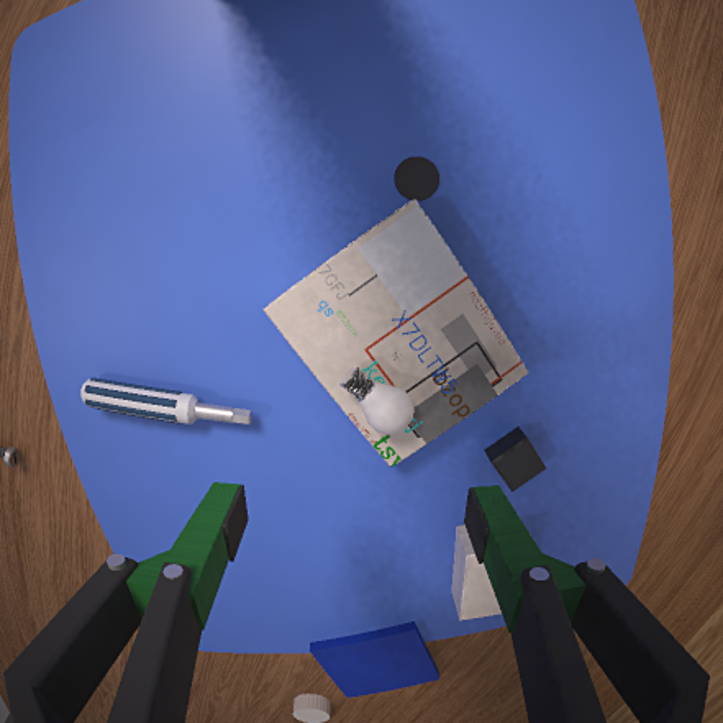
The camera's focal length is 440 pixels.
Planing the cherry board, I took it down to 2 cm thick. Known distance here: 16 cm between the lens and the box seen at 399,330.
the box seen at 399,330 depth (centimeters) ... 16
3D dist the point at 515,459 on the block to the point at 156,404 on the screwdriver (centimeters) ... 15.7
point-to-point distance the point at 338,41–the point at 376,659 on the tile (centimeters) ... 32.9
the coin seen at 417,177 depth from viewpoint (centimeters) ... 15.9
